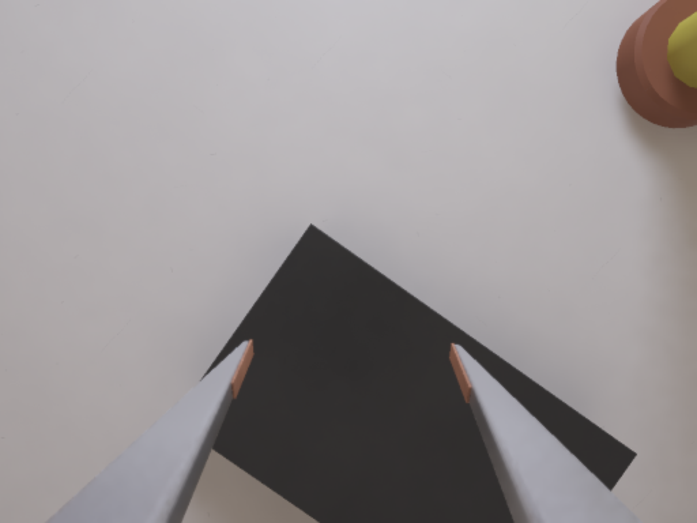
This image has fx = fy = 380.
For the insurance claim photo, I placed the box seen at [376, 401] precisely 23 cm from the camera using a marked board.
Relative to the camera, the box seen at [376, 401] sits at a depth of 23 cm.
